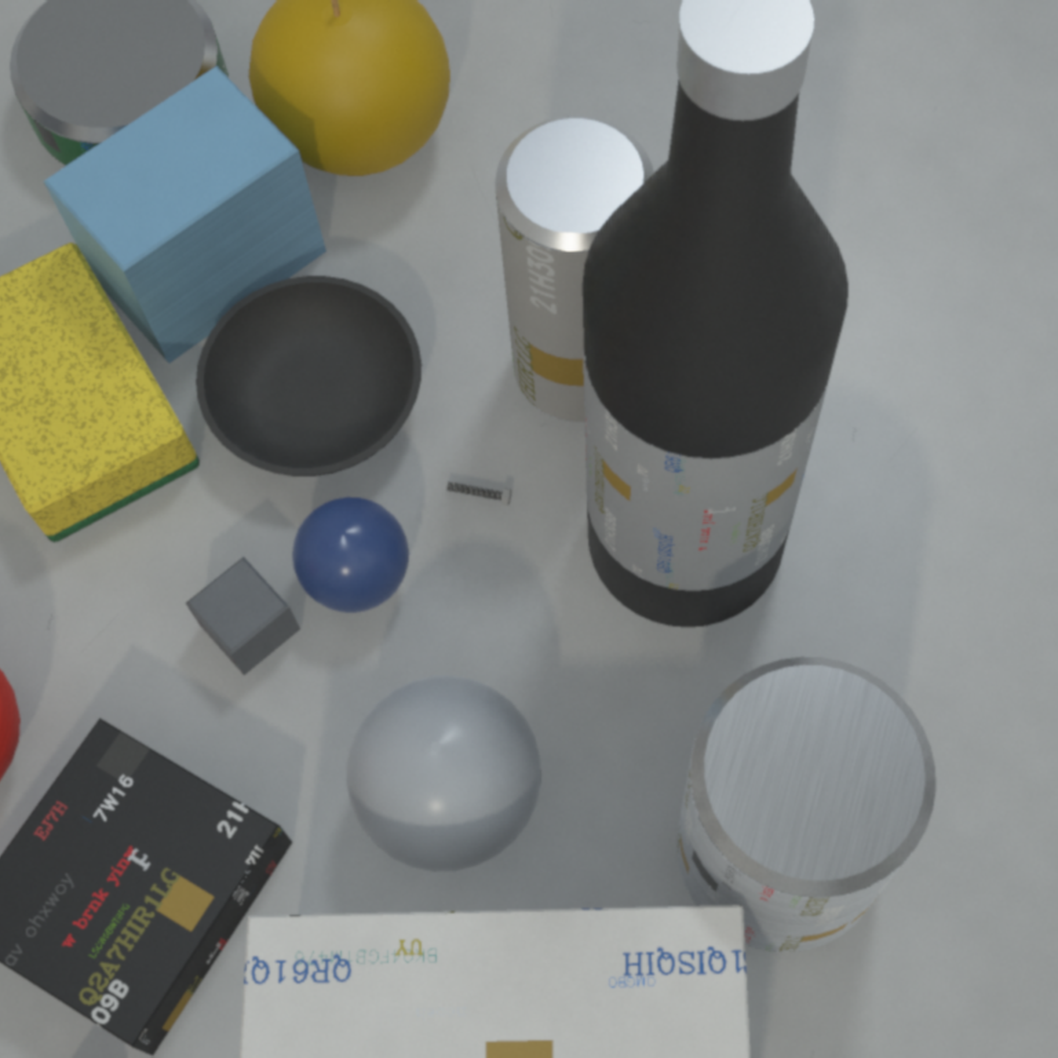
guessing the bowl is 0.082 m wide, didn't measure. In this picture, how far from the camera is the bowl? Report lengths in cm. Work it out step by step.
Real span: about 8.6 cm
Endpoints: (197, 376), (420, 376)
Apparent span = 420 - 197 = 223 px
Focal length: about 1720 px
Depth = focal length * real span / apparent span = 1720 * 8.6 / 223 = 66.3 cm
